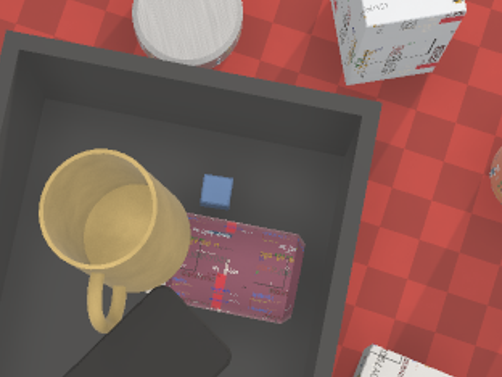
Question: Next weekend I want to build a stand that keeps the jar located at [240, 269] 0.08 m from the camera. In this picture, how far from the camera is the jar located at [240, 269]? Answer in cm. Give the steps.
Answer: Real size ≈ 8.3 cm
Endpoints: (186, 258), (298, 280)
Apparent size = √((298 − 186)² + (280 − 258)²) = 114 px
Focal length ≈ 1670 px
Depth = focal length × real size / apparent size = 1670 × 8.3 / 114 = 121.6 cm
